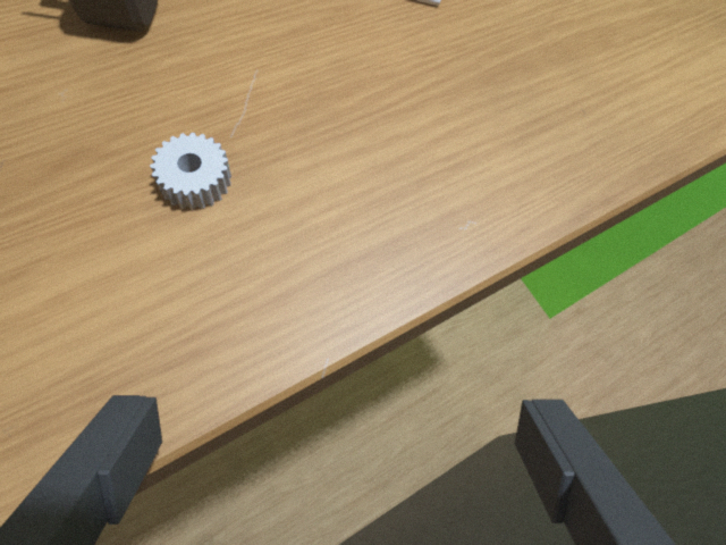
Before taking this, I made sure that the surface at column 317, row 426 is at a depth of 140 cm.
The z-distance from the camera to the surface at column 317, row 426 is 140 cm.
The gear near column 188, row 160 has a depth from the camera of 21 cm.
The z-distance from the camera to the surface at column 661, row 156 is 26 cm.
